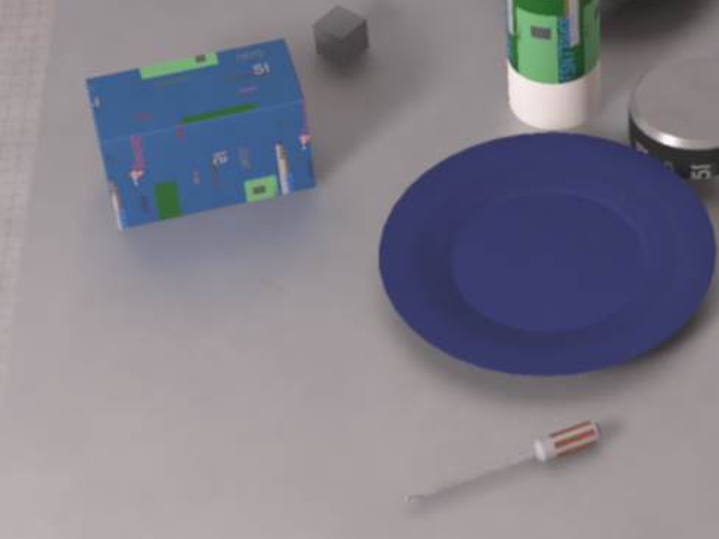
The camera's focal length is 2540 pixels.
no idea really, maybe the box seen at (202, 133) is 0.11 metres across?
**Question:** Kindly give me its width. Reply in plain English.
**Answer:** 0.13 metres wide.

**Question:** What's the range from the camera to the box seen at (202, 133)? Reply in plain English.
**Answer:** The box seen at (202, 133) sits about 1.56 metres away.

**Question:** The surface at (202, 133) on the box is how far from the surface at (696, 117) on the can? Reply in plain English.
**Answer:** Estimated: 0.31 metres.

